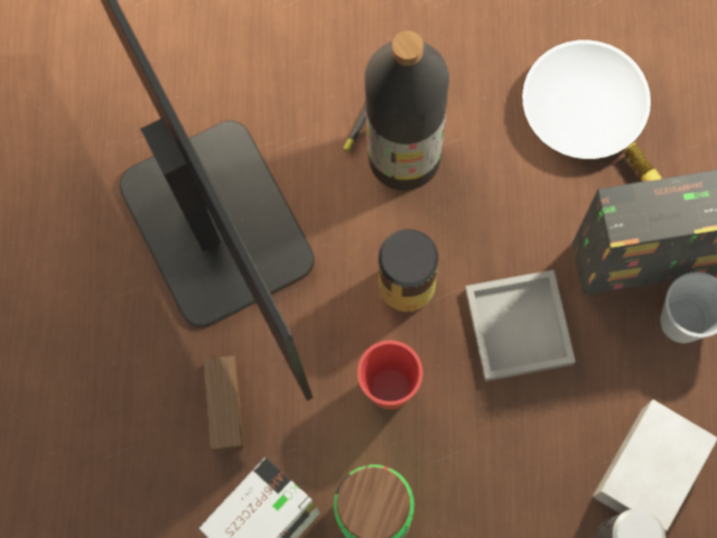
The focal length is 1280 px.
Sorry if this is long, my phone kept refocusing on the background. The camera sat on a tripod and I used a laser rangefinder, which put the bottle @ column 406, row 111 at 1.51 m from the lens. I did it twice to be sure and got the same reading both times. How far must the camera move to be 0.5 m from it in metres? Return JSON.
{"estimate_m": 1.01}
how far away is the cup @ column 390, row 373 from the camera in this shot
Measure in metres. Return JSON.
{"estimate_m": 1.7}
